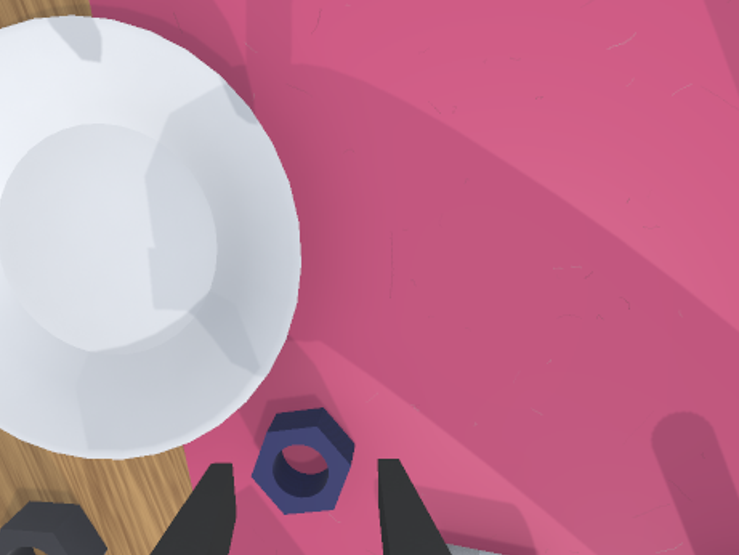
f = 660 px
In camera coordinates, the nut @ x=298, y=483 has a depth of 9.7 in.
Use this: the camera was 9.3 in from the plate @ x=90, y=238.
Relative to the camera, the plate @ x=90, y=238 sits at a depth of 9.3 in.
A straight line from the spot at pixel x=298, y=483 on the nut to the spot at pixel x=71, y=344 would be 4 in long.
